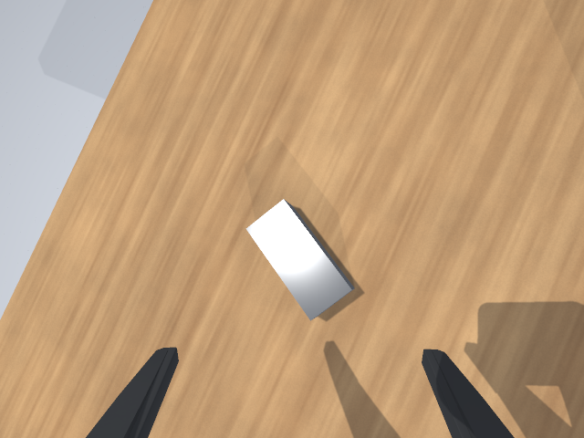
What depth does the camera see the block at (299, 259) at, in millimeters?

about 206 millimeters

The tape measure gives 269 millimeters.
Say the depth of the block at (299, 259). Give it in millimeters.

269 millimeters

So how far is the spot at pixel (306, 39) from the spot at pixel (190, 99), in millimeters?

about 112 millimeters

